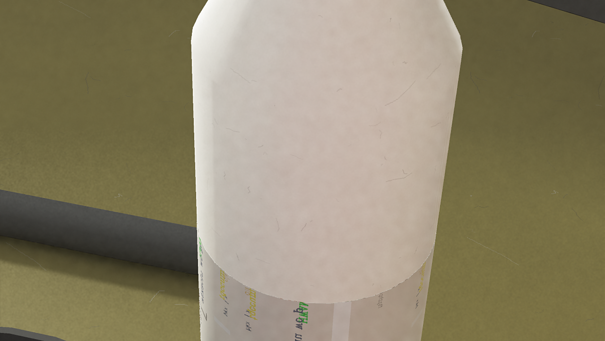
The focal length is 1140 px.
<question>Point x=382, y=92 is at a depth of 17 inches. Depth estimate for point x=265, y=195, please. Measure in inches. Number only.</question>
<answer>18</answer>
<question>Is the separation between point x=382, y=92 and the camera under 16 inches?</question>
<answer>No.</answer>
